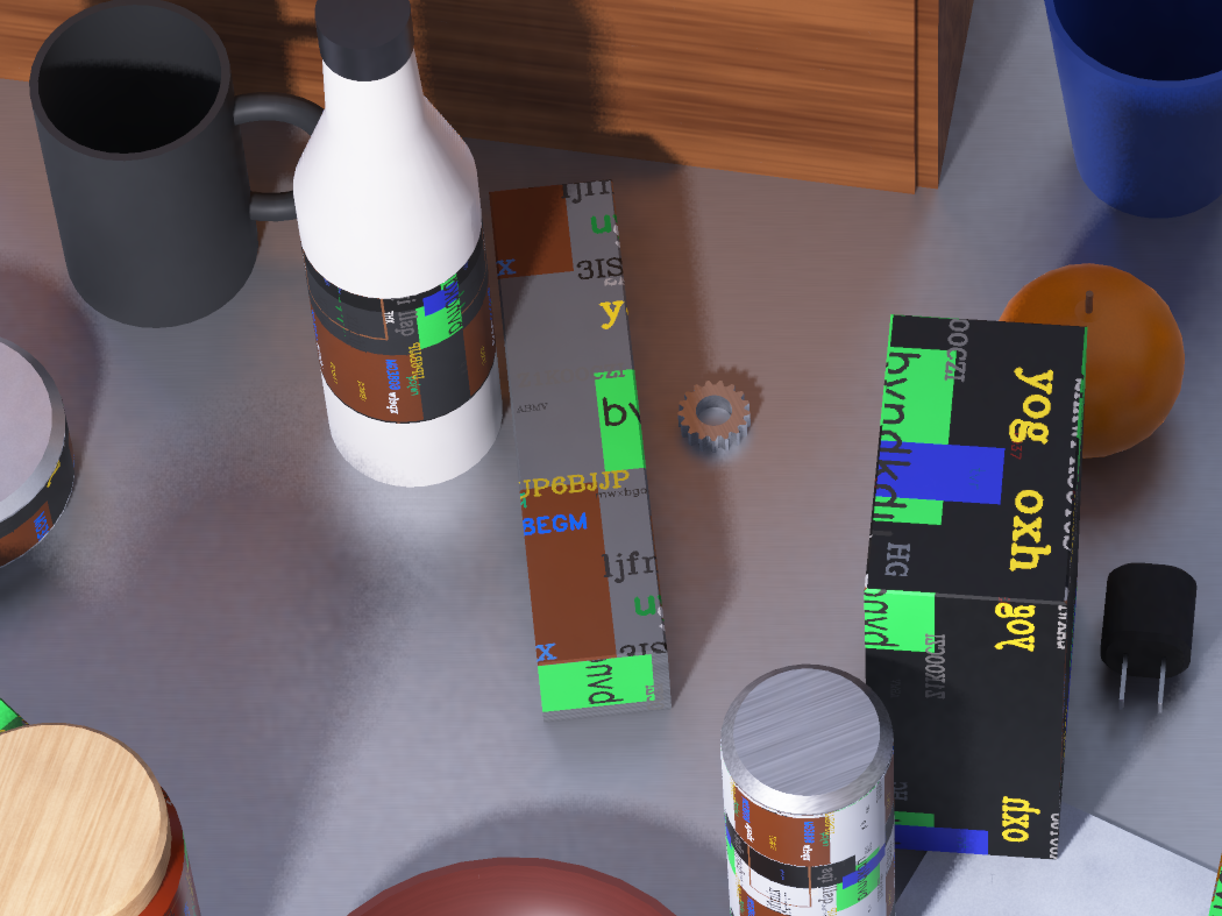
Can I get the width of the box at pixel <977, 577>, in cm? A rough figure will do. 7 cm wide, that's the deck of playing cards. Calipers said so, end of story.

6 cm

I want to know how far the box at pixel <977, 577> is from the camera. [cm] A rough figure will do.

183 cm

